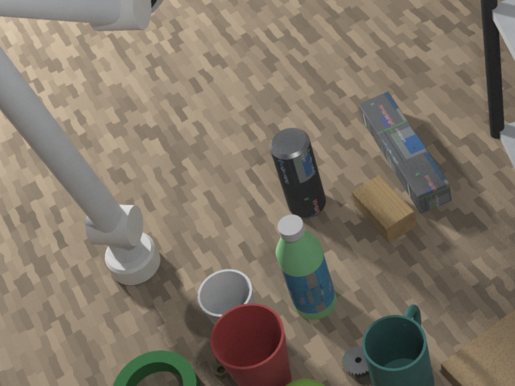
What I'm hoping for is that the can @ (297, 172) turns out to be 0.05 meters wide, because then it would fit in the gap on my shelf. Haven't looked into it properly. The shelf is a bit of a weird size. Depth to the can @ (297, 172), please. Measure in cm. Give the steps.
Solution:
Physical size ≈ 5.2 cm
Edges: (279, 179), (317, 166)
Size in pixels = sqrt((317 - 279)^2 + (179 - 166)^2) = 40 px
Focal length ≈ 1040 px
Distance = focal length * physical size / size in pixels = 1040 * 5.2 / 40 = 135.2 cm
